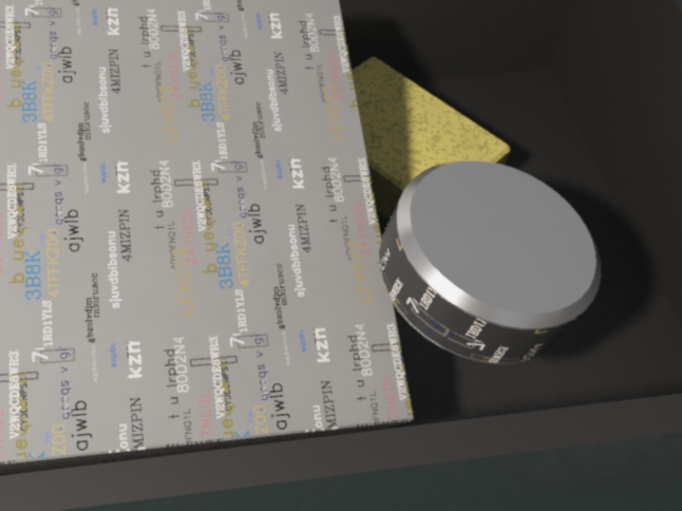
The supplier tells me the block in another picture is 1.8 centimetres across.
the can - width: 8.1 centimetres
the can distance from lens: 31.6 centimetres
